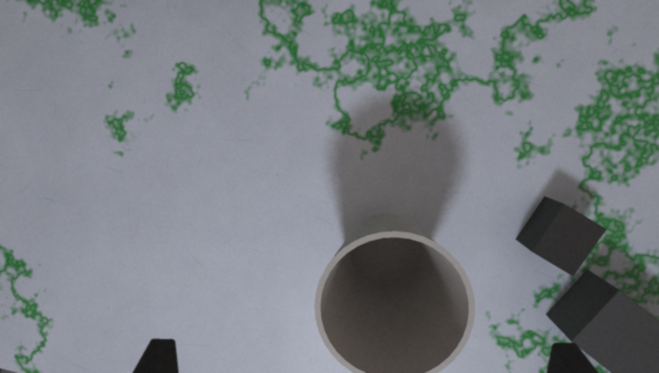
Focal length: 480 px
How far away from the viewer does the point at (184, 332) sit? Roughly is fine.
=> 36 cm.
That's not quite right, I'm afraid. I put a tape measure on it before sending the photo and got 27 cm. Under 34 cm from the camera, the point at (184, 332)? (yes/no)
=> Yes.
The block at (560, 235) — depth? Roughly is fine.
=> 22 cm.
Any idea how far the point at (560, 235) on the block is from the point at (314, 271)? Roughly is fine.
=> 12 cm.
